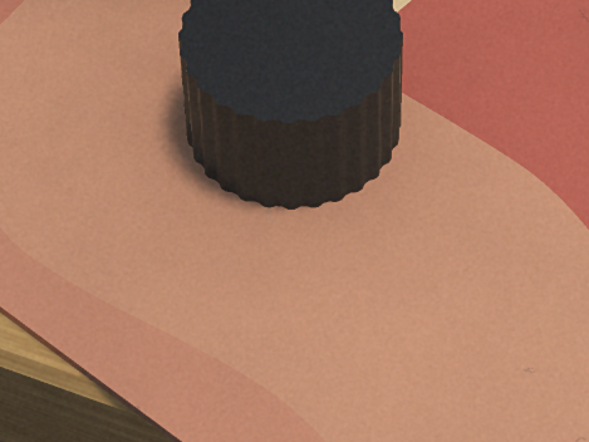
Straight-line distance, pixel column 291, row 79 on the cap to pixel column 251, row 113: 0.009 meters.
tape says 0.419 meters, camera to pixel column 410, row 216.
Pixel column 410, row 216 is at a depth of 0.419 meters.
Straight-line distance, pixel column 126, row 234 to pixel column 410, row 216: 0.046 meters.
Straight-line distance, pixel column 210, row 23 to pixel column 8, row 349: 0.062 meters.
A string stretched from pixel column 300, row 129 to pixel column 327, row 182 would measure 0.016 meters.
